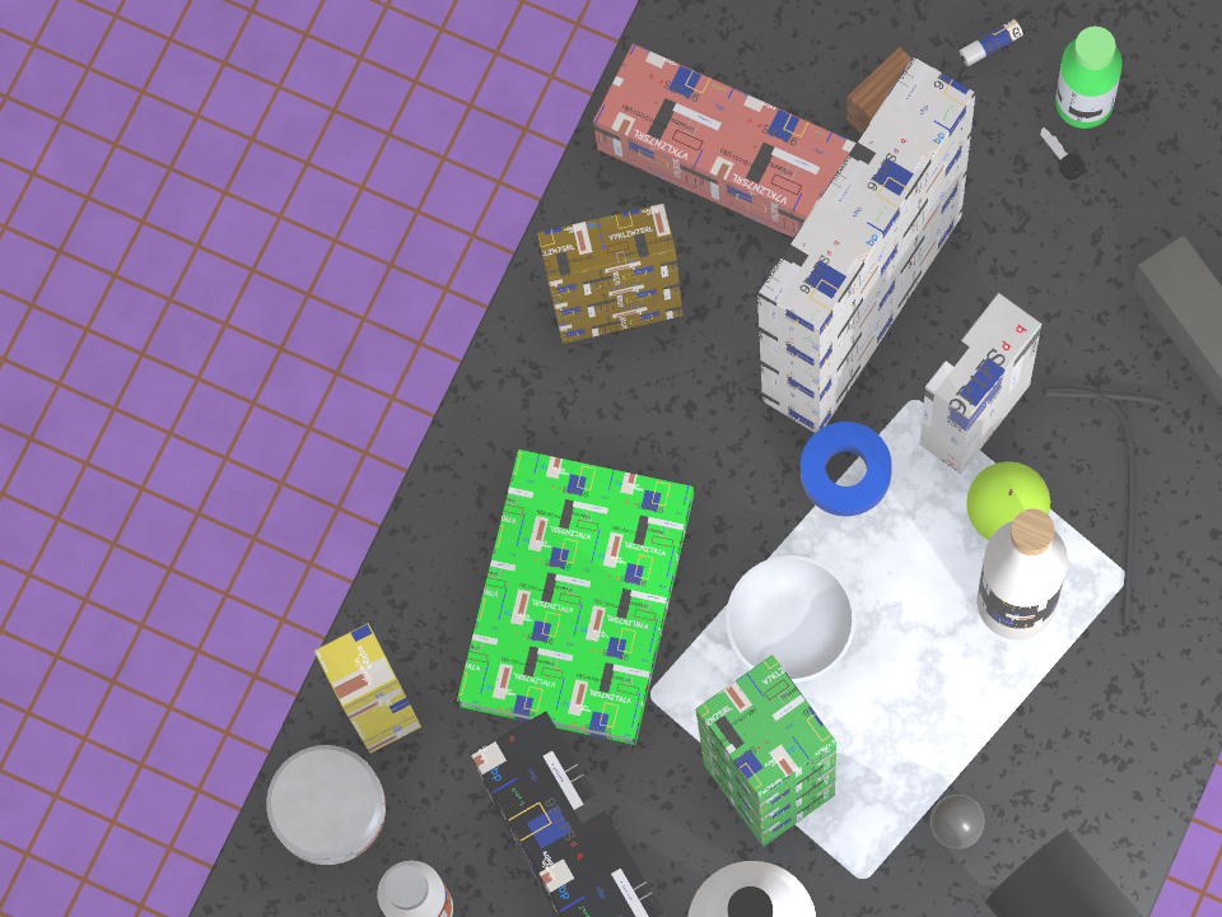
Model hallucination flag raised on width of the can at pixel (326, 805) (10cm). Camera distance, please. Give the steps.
Physical span ≈ 8.9 cm
Edge pixels: (284, 762), (368, 847)
Span in pixels = √((368 - 284)² + (847 - 762)²) = 120 px
Focal length ≈ 4030 px
Depth = focal length · physical span / span in pixels = 4030 · 8.9 / 120 = 298.9 cm
